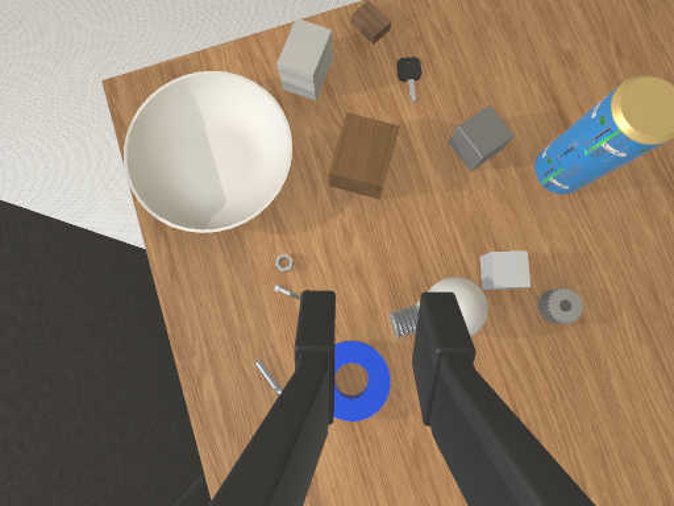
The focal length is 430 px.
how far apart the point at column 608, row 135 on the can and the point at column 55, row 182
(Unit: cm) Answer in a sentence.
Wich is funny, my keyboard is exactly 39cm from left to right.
Taking depth into account, the point at column 608, row 135 on the can and the point at column 55, row 182 are 155.4 cm apart.

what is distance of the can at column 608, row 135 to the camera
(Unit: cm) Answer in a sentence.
The can at column 608, row 135 is at a depth of 31.6 cm.

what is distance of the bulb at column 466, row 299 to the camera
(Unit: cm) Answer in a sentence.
In camera coordinates, the bulb at column 466, row 299 has a depth of 36.2 cm.

